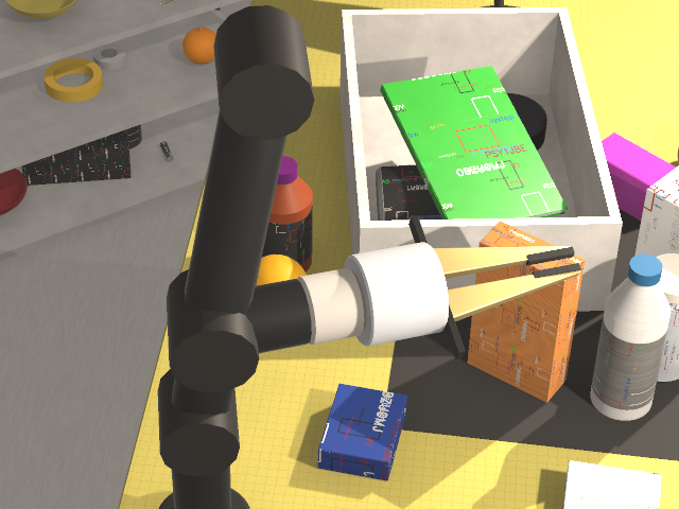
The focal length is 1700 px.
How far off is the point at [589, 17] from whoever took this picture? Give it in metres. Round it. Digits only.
2.2
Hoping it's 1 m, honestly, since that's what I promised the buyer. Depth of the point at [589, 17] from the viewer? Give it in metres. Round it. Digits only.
2.2
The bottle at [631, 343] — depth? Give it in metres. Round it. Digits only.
1.6
